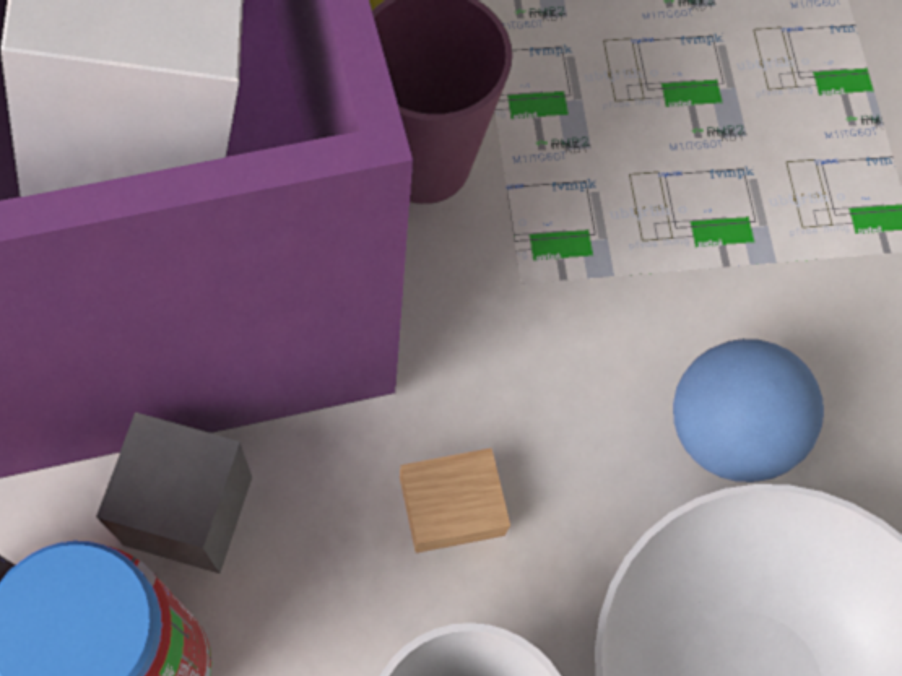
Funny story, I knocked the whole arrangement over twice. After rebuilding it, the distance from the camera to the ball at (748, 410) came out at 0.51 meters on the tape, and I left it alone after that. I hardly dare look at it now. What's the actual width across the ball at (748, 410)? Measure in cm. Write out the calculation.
Depth ≈ 51.0 cm (given)
Endpoints: (673, 410), (823, 410)
Span in pixels = 823 − 673 = 150 px
Focal length ≈ 1140 px
Real span = depth × span in pixels ÷ focal length = 51.0 × 150 ÷ 1140 = 6.7 cm
